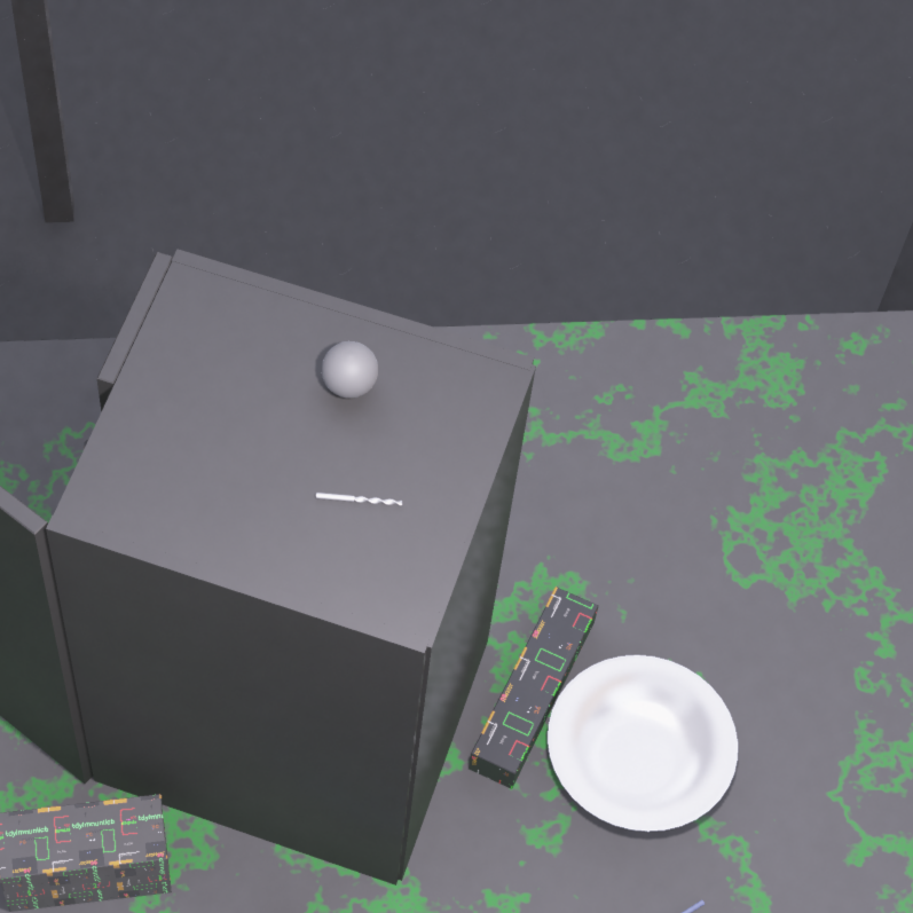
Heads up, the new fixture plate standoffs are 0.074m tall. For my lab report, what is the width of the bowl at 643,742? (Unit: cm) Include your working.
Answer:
Depth ≈ 215.8 cm
Edge pixels: (549, 742), (737, 742)
Size in pixels = 737 - 549 = 188 px
Focal length ≈ 2360 px
Real size = depth × size in pixels / focal length = 215.8 × 188 / 2360 = 17.2 cm
